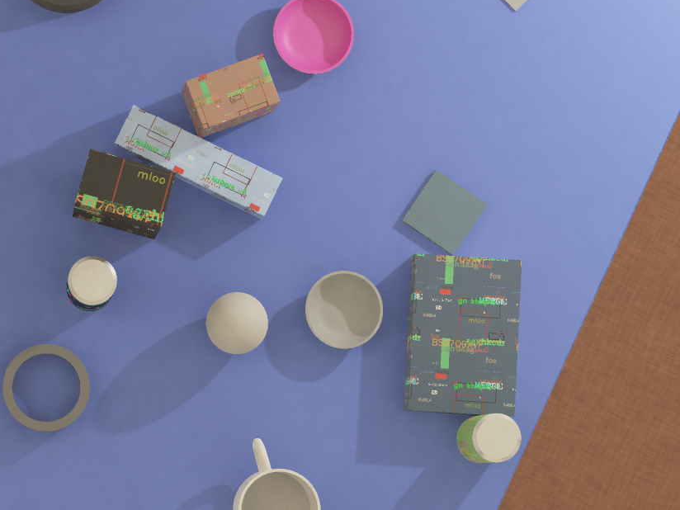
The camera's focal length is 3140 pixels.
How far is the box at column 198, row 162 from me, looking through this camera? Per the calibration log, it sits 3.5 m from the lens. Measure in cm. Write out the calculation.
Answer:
Distance: about 350.0 cm (given)
There's nothing to calculate: the depth is 350.0 cm.
